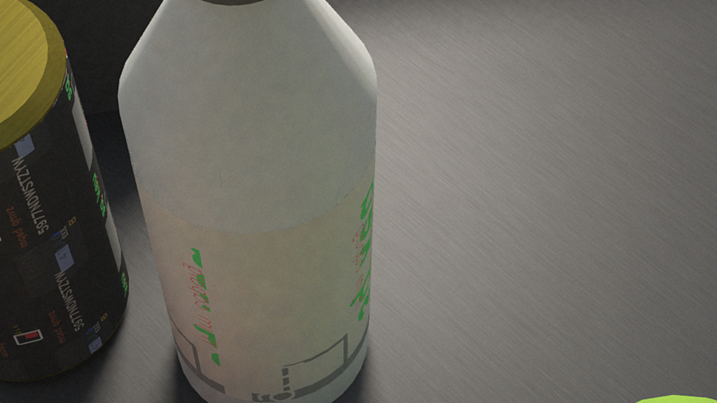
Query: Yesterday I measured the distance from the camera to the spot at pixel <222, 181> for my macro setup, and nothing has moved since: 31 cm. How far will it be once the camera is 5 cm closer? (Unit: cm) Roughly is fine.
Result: 26 cm
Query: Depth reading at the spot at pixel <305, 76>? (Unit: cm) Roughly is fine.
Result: approximately 30 cm
